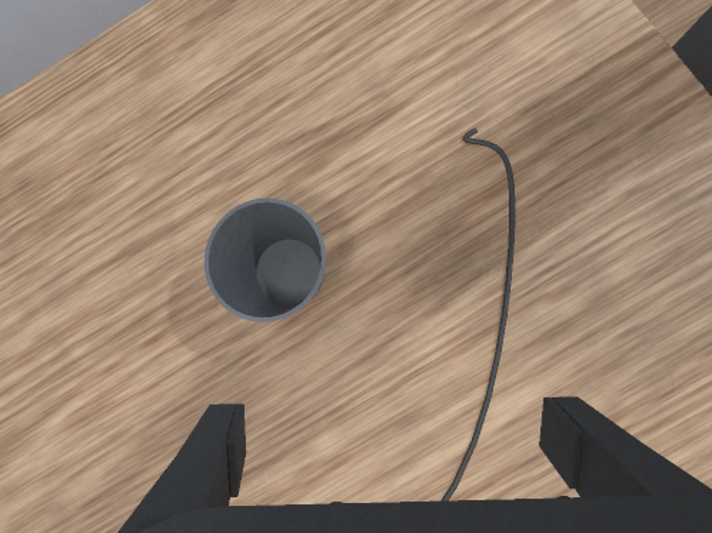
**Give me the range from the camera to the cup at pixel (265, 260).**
about 16.9 in

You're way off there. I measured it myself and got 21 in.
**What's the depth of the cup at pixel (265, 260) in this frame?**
21 in

